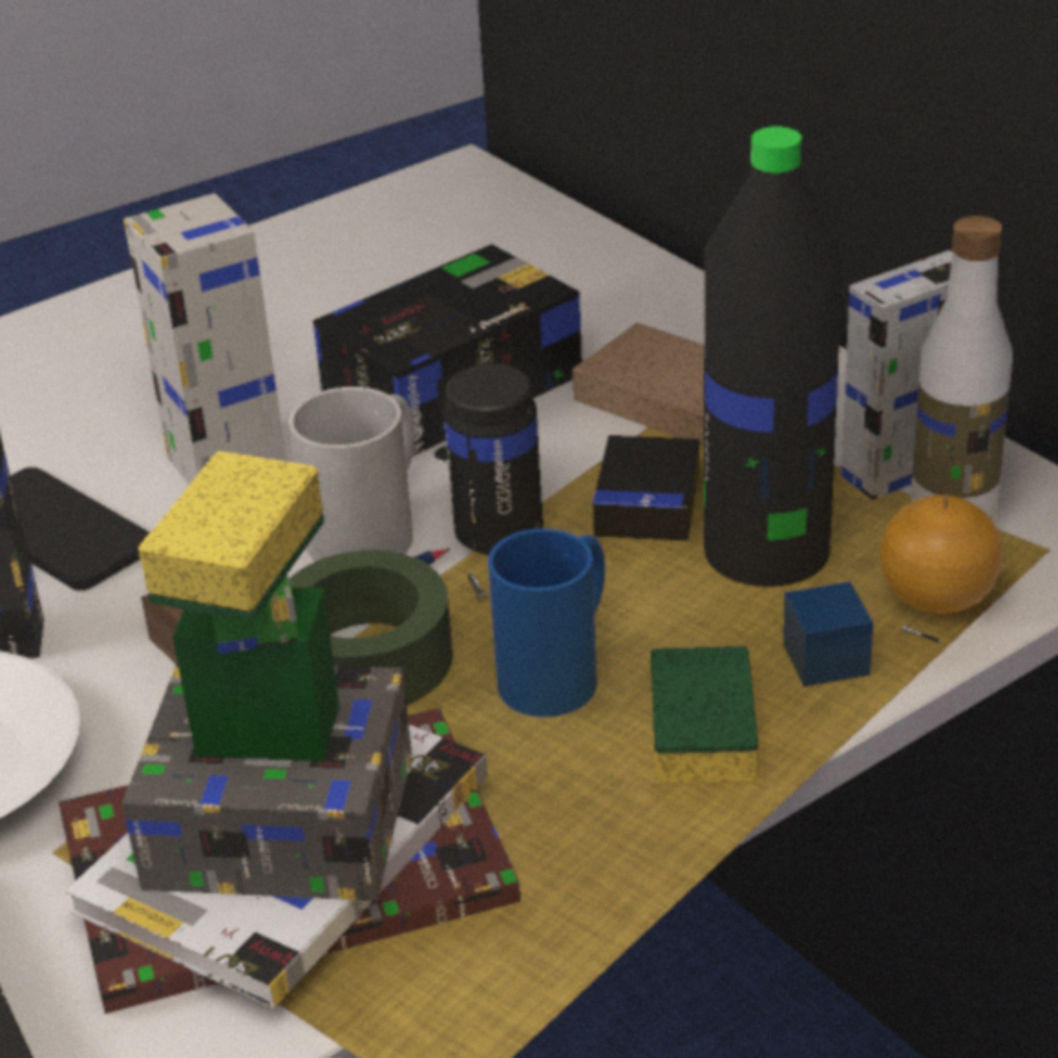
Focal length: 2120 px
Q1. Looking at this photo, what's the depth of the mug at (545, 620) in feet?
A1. 4.3 ft

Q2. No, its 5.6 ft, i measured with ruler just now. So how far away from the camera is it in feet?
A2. 5.6 ft

